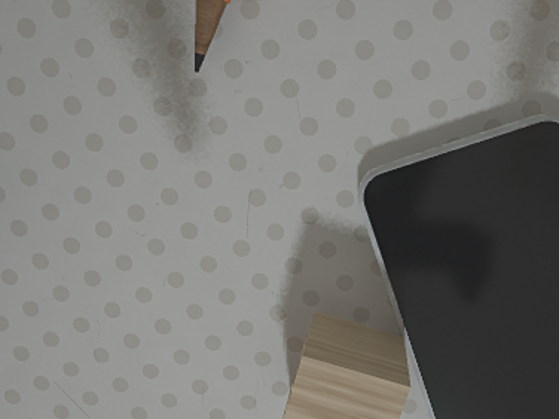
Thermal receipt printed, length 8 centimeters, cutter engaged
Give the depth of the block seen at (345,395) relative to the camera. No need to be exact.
The camera is 16 centimeters from the block seen at (345,395).
